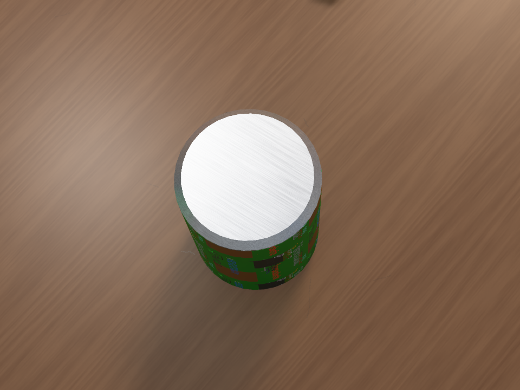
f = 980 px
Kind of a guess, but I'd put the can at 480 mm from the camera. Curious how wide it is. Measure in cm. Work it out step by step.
Depth ≈ 48.2 cm
Endpoints: (188, 227), (320, 168)
Apparent size = √((320 − 188)² + (227 − 168)²) = 145 px
Actual size = depth × apparent size ÷ focal length = 48.2 × 145 ÷ 980 = 7.1 cm
